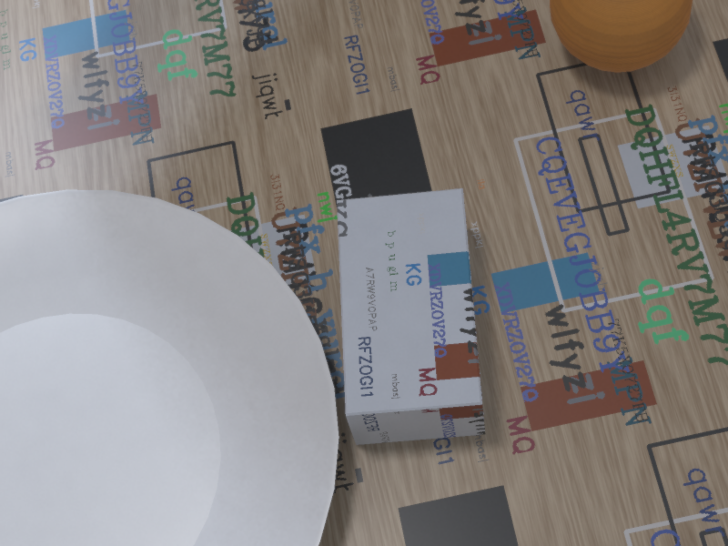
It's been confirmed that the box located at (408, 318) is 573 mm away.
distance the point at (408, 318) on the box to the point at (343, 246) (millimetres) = 46
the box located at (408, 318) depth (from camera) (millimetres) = 573
